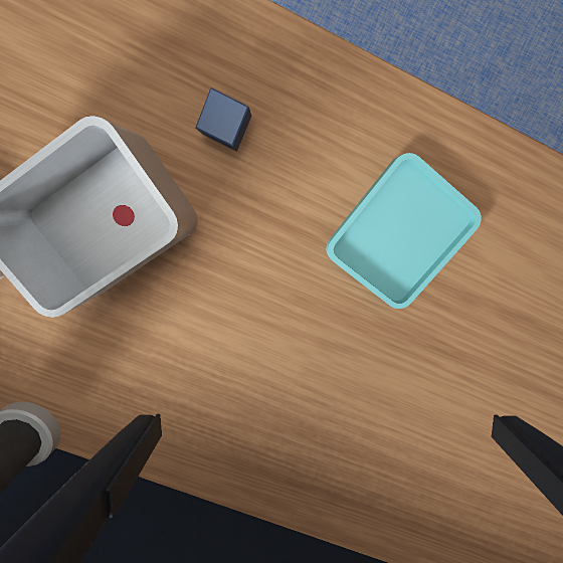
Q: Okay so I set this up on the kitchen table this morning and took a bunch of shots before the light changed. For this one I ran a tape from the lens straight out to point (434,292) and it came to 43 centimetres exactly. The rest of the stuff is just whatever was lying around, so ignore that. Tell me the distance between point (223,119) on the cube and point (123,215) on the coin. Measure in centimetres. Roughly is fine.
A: About 16 centimetres.
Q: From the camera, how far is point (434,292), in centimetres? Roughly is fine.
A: 43 centimetres.
